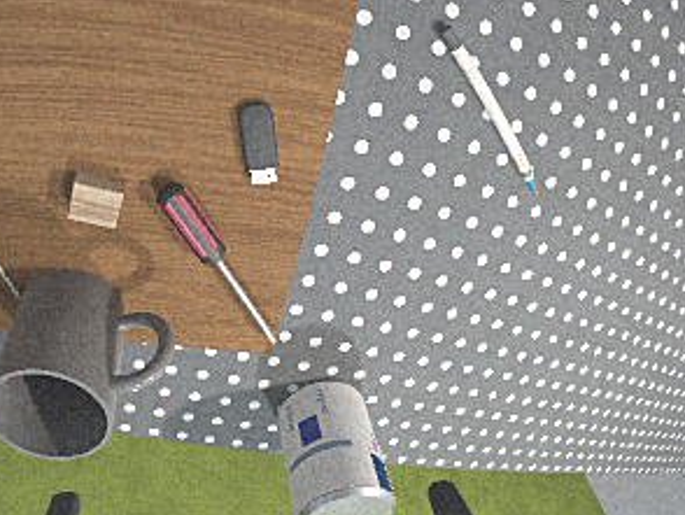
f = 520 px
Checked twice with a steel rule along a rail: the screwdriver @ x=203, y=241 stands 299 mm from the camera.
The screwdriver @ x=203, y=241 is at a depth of 299 mm.
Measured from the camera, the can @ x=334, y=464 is 336 mm away.
